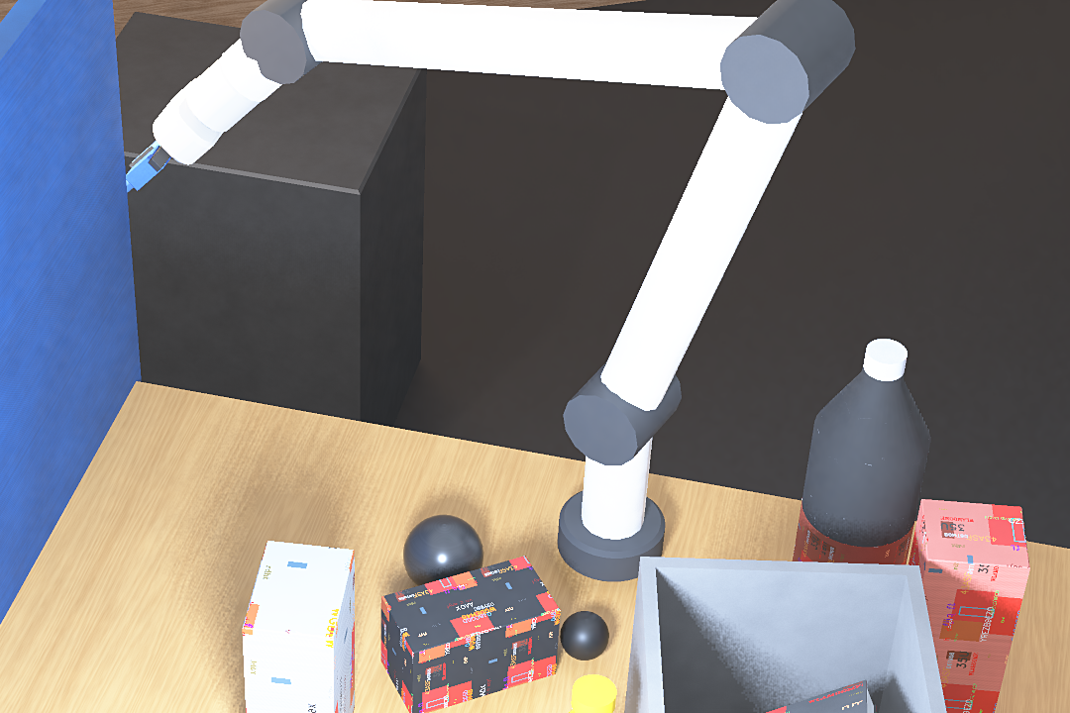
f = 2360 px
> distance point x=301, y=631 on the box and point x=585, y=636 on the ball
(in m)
In the real scene, point x=301, y=631 on the box and point x=585, y=636 on the ball are separated by 0.29 m, point to point.
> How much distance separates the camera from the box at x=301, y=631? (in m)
The distance between the lens and the box at x=301, y=631 is 1.68 m.
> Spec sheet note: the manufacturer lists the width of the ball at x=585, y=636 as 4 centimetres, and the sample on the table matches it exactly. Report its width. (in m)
For the ball at x=585, y=636, the width is 0.04 m.
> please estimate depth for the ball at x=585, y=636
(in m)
The ball at x=585, y=636 sits 1.94 m from the camera.
